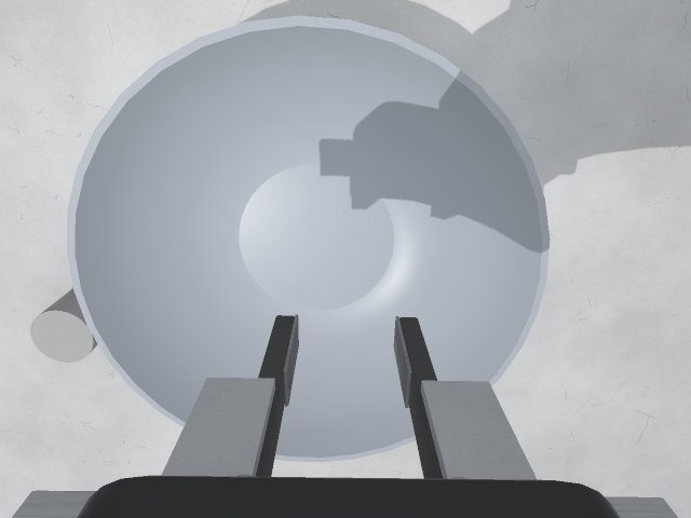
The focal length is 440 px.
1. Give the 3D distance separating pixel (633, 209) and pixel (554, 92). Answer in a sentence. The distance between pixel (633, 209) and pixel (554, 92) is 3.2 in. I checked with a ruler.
It's 3.2 in, as stated.
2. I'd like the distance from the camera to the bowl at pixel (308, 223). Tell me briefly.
9.2 in.
